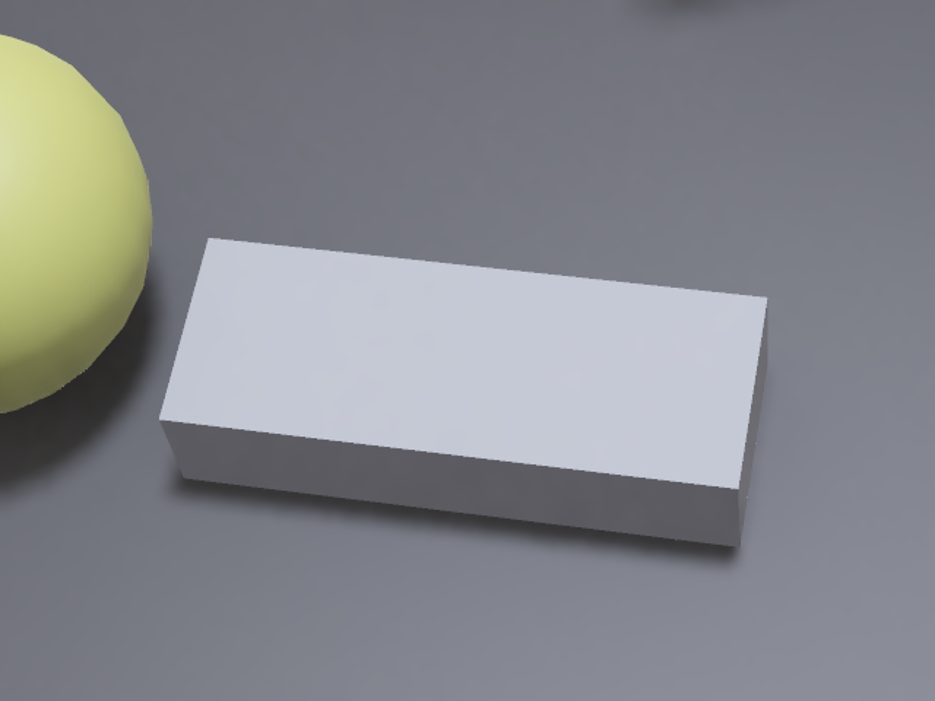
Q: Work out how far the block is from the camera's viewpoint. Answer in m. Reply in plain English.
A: 0.489 meters or so.
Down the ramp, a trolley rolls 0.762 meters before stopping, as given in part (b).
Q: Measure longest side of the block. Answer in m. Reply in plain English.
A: close to 0.109 meters
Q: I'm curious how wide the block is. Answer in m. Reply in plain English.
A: Close to 0.046 meters.
